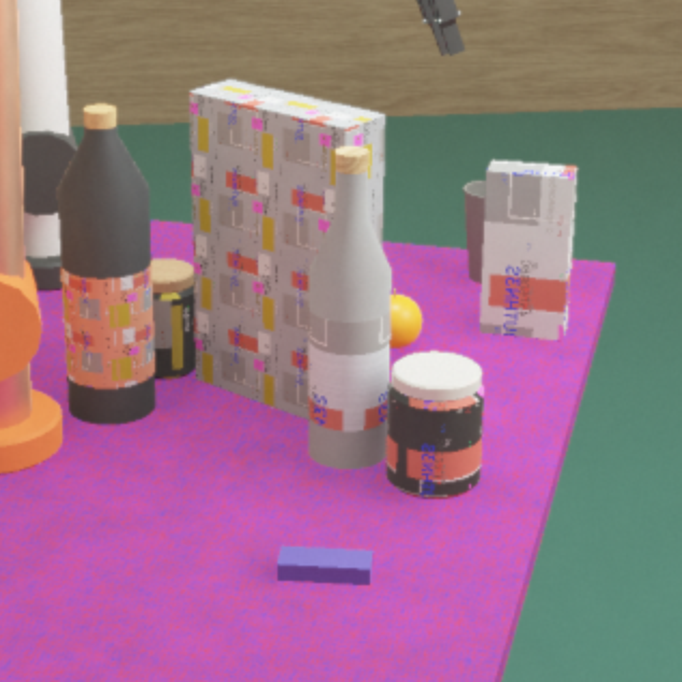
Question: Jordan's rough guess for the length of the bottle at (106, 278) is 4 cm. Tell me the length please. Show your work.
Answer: Depth: about 169.9 cm
Endpoints: (100, 106), (111, 424)
Size in pixels = sqrt((111 - 100)^2 + (424 - 106)^2) = 318 px
Focal length: about 1760 px
True size = depth * size in pixels / focal length = 169.9 * 318 / 1760 = 30.7 cm
